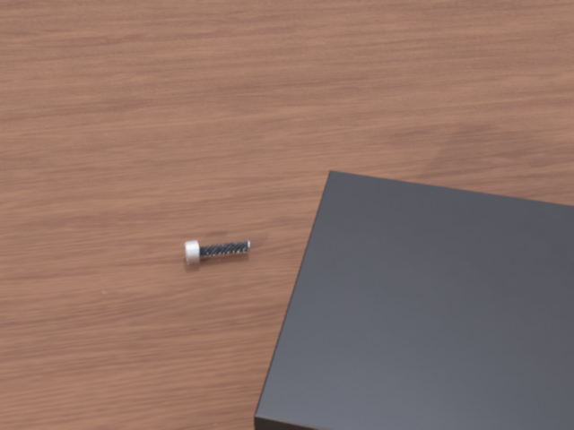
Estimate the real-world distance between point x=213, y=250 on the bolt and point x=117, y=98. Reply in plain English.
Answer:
It comes to 0.228 metres.
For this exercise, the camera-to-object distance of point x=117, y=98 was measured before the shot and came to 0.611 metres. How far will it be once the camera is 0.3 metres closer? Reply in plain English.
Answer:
Going by the figure you gave, it's 0.311 metres.
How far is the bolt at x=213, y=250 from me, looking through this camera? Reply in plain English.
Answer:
That's 0.449 metres.
